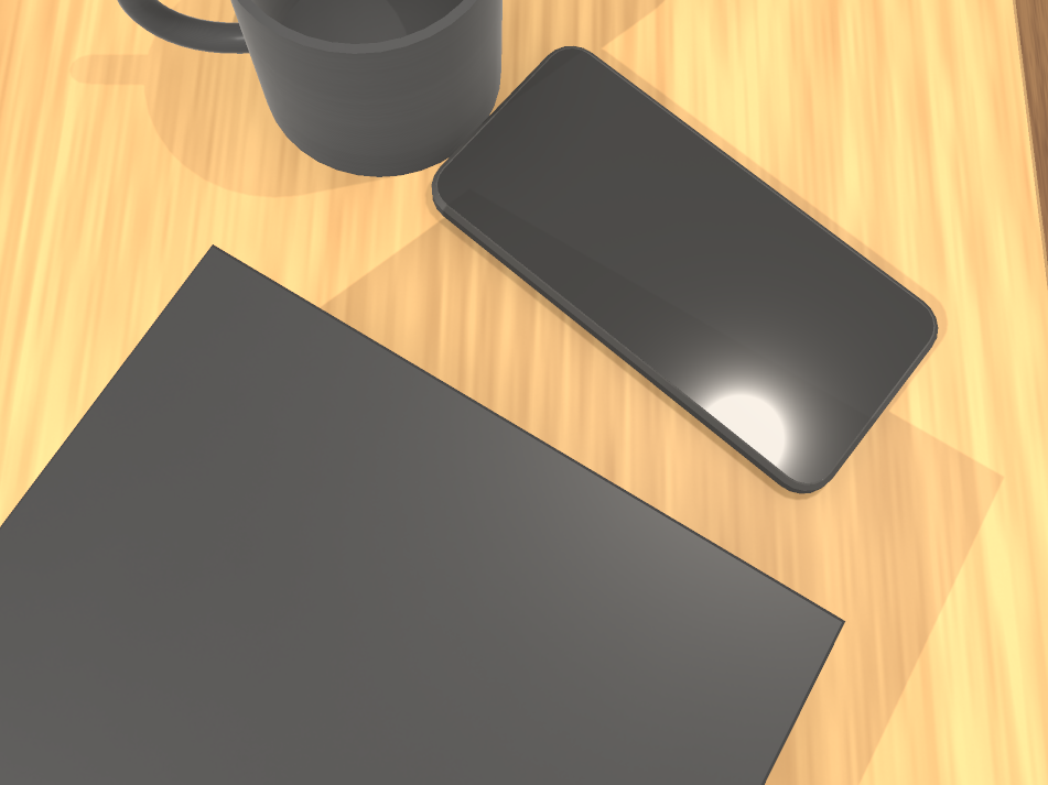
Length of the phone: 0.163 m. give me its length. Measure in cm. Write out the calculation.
True size ≈ 16.3 cm (as stated)
There's nothing to calculate: the length is 16.3 cm.
